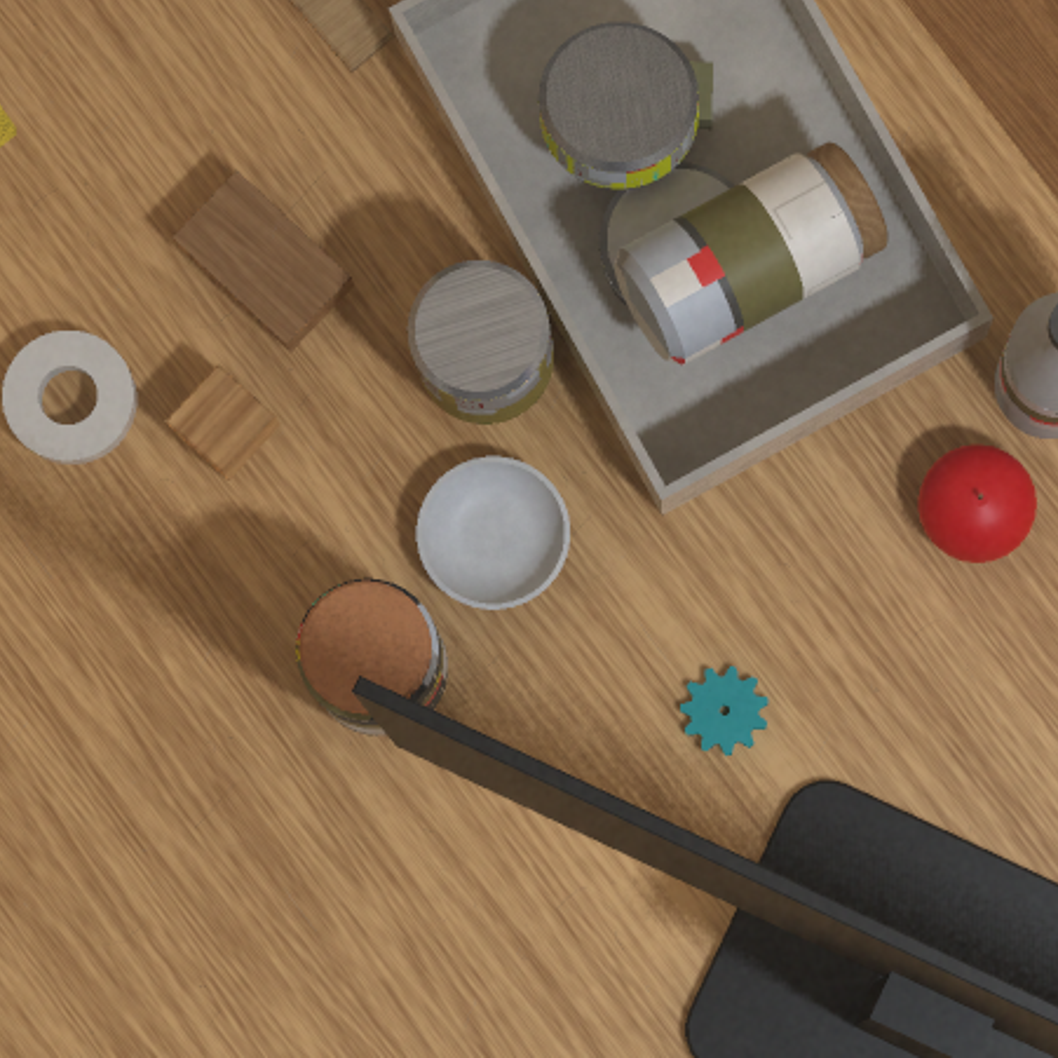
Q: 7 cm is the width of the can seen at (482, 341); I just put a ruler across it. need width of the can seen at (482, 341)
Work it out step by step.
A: True size = 7.0 cm (your figure)
Answer: 7.0 cm
